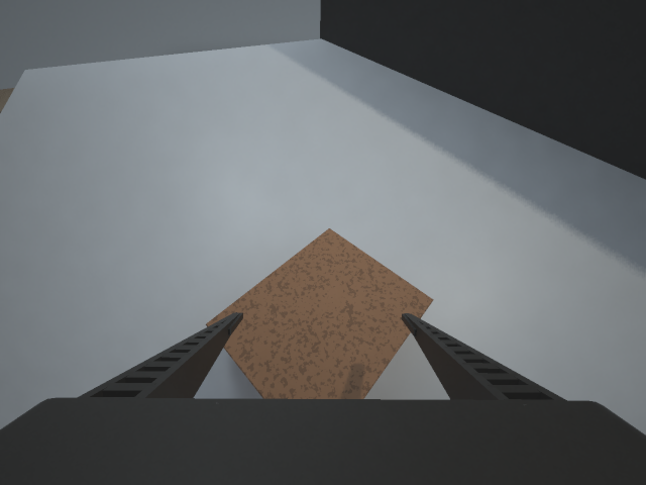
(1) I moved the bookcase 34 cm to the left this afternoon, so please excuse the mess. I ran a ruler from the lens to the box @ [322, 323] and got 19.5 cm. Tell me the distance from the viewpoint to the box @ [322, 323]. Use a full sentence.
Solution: The box @ [322, 323] sits 19.5 cm from the camera.
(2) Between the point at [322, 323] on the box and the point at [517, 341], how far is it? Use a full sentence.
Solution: Taking depth into account, the point at [322, 323] on the box and the point at [517, 341] are 21.1 cm apart.
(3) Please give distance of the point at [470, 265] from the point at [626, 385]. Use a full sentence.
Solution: The vector from the point at [470, 265] to the point at [626, 385] has a length of 16.3 cm.
